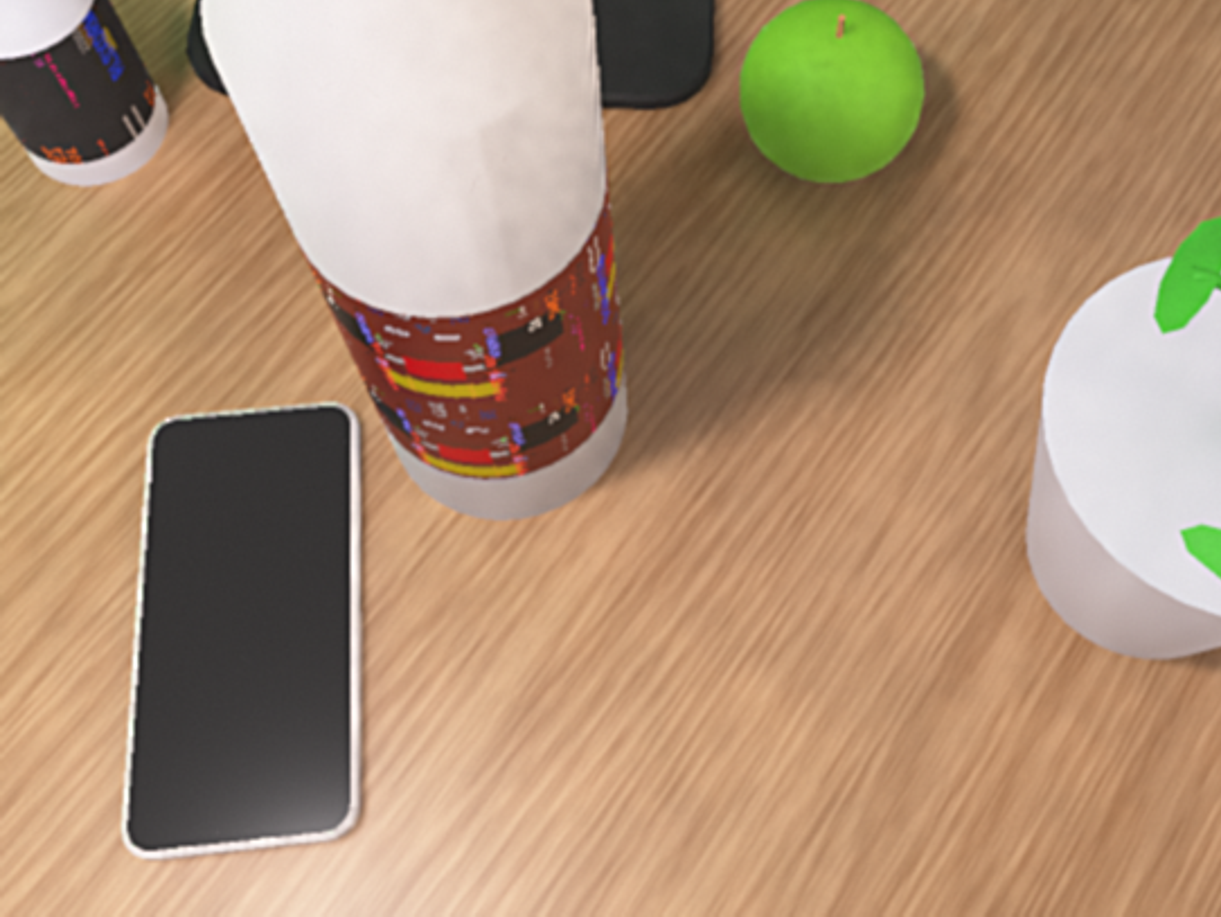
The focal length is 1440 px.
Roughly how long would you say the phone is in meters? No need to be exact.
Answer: My estimate is 0.15 m.
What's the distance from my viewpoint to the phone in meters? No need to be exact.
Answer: The phone sits about 0.49 m away.
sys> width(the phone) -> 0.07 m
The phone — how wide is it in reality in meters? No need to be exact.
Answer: 0.07 m wide.
